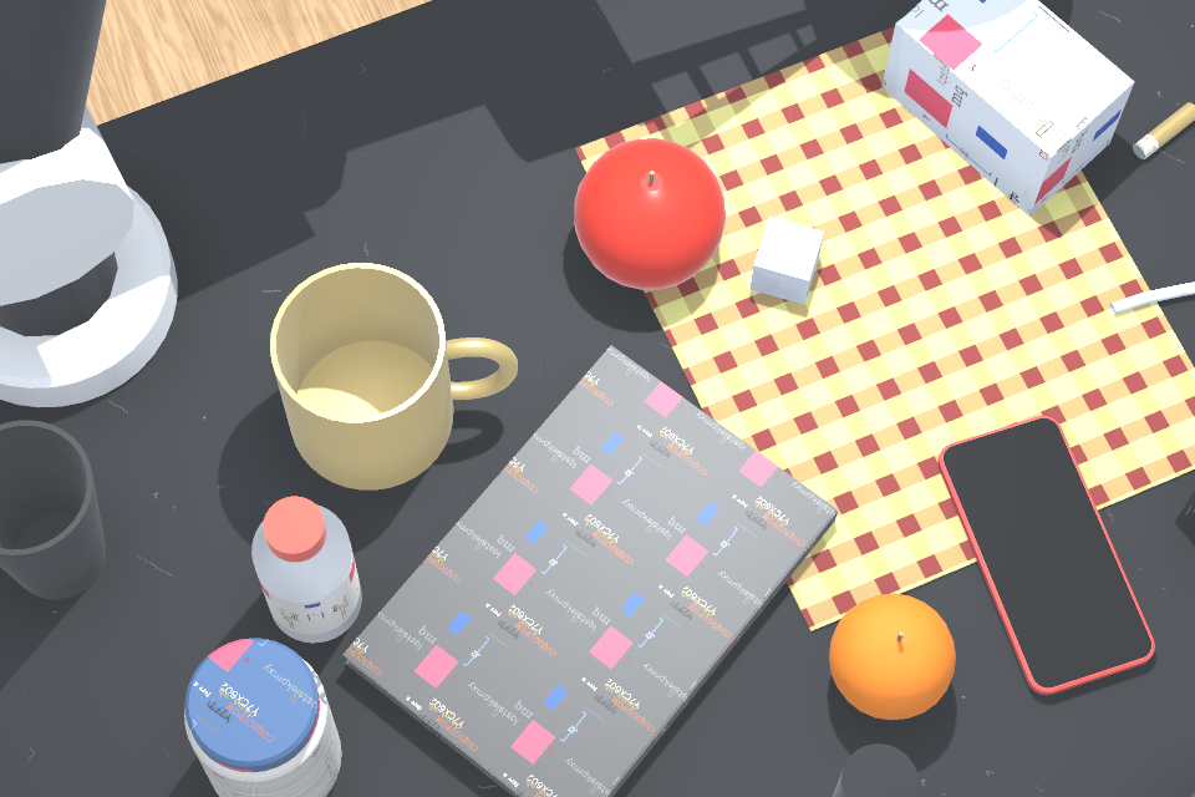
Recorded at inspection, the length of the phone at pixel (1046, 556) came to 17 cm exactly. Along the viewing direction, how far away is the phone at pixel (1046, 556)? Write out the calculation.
Actual size ≈ 17.0 cm (as stated)
Edges: (994, 429), (1097, 678)
Size in the image = √((1097 − 994)² + (678 − 429)²) = 269 px
Focal length ≈ 2540 px
Distance from the camera = focal length × actual size ÷ size in the image = 2540 × 17.0 ÷ 269 = 160.5 cm
